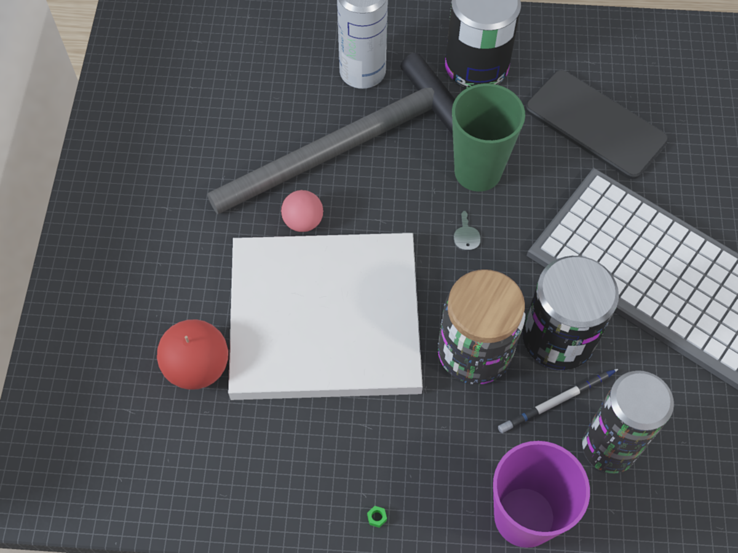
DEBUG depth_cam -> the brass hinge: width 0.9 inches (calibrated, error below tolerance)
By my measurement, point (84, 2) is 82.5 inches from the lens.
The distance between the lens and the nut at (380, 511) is 36.9 inches.
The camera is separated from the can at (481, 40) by 42.8 inches.
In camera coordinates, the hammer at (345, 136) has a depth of 43.6 inches.
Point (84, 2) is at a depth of 82.5 inches.
